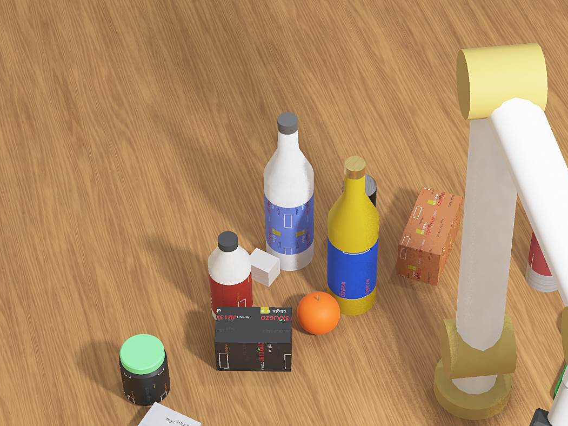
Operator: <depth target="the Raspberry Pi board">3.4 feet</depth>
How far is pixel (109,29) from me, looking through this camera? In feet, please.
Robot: 9.1 feet or so.
